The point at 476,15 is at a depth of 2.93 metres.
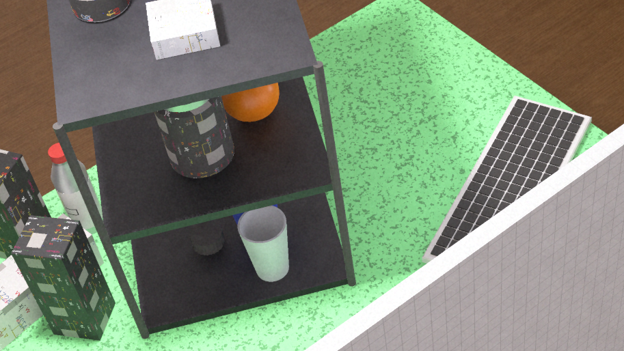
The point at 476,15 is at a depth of 2.93 metres.
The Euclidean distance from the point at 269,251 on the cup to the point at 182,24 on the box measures 0.33 metres.
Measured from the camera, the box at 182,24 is 1.14 metres away.
